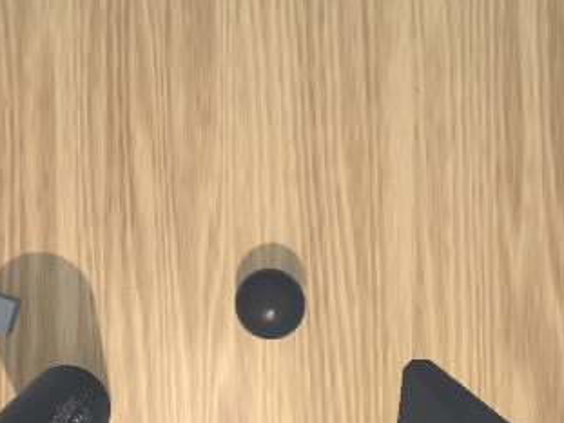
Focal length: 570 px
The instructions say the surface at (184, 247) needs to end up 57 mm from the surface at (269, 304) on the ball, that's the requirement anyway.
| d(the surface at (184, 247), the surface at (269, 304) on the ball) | 67 mm |
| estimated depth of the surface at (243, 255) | 343 mm |
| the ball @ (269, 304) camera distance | 306 mm |
